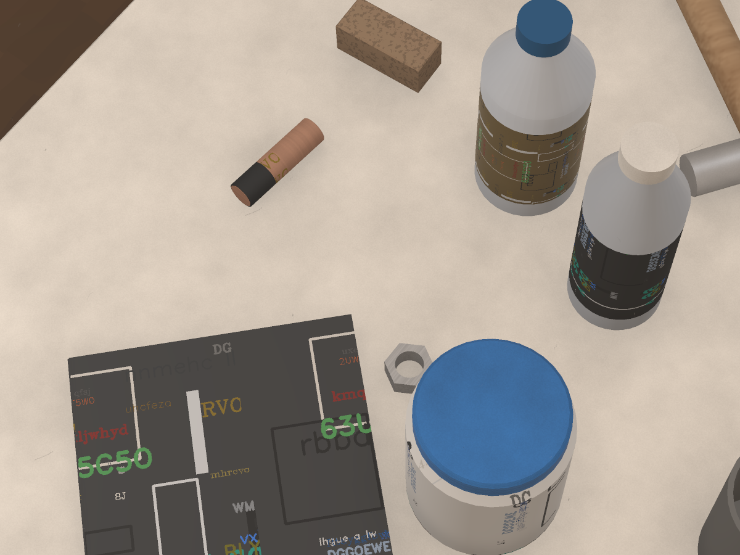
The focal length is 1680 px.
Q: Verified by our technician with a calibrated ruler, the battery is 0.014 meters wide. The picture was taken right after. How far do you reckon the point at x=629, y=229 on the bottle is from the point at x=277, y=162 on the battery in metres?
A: 0.189 meters.
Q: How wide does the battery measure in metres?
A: 0.014 meters.
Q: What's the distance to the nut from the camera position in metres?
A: 0.756 meters.
